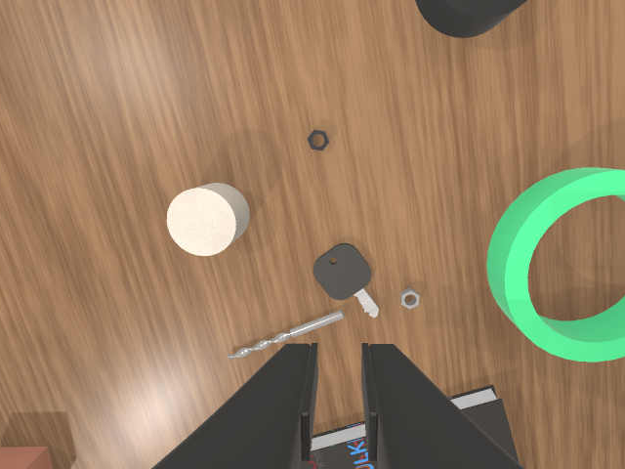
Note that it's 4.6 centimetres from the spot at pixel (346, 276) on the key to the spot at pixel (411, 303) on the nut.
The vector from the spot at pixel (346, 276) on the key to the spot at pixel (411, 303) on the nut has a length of 4.6 centimetres.
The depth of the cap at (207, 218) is 20.5 centimetres.
